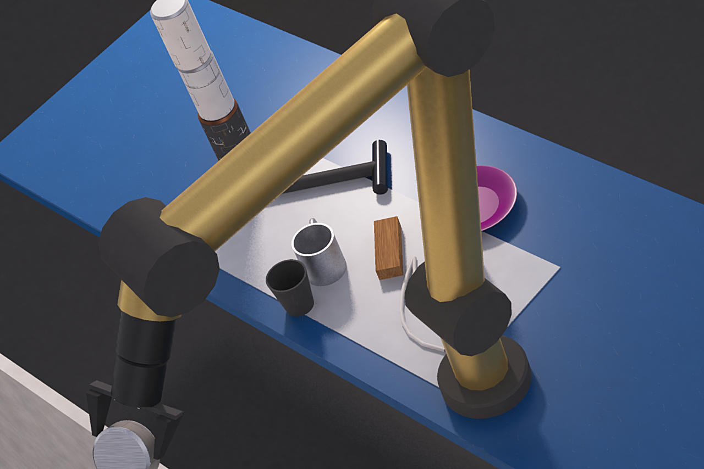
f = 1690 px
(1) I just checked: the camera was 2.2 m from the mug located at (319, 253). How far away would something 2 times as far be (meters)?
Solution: 4.4 m
